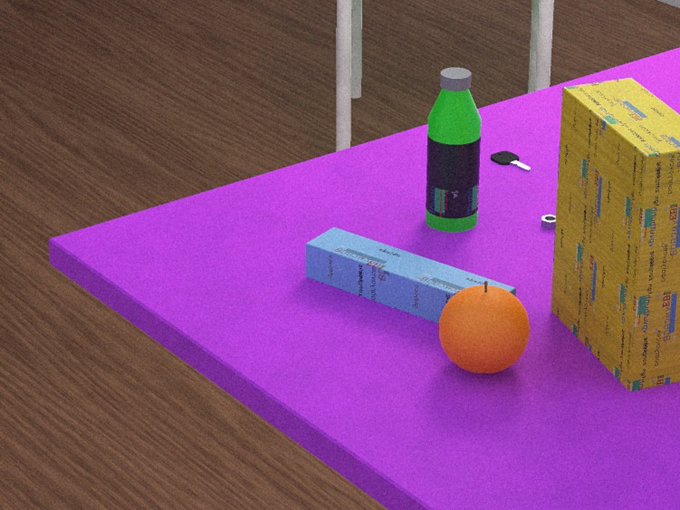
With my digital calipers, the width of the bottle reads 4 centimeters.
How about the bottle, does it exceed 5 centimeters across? No.
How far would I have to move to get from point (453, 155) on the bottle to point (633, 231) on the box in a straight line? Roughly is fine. About 26 centimeters.
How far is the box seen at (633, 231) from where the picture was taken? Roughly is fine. About 138 centimeters.
